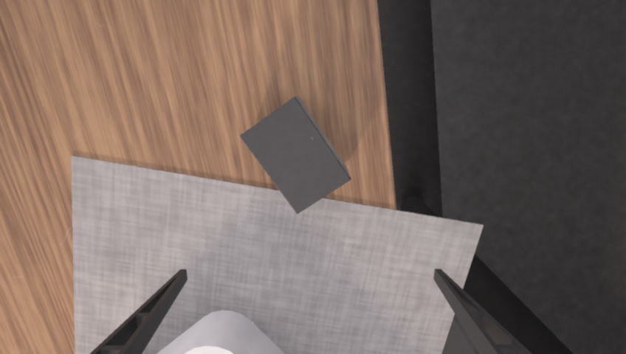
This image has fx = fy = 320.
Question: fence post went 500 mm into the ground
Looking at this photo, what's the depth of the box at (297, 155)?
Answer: 198 mm.

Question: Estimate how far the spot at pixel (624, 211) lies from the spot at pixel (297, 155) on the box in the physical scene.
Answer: 525 mm.

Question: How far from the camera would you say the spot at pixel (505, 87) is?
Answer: 699 mm.

